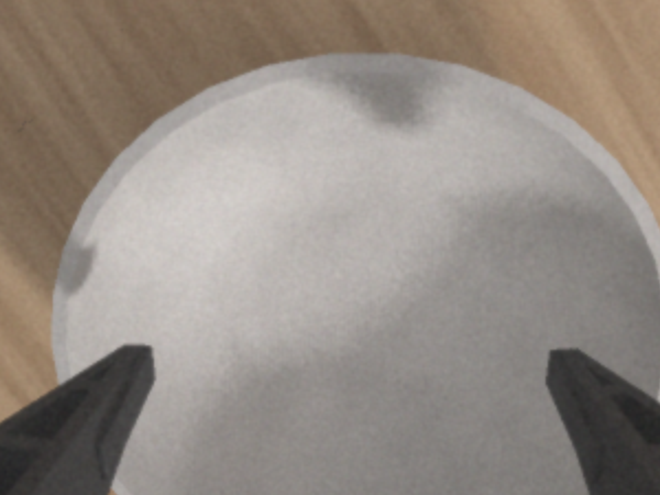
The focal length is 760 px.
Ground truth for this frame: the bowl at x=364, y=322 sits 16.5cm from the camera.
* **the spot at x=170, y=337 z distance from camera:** 16.1cm.
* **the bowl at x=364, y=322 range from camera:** 16.5cm.
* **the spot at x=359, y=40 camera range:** 14.7cm.
